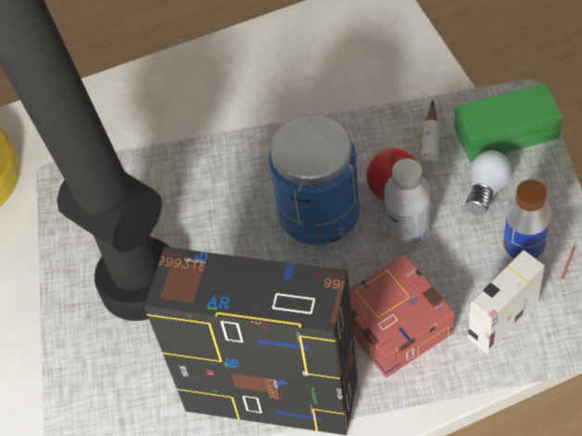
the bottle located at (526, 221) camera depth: 1137 mm
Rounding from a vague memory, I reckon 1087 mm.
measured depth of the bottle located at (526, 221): 1137 mm
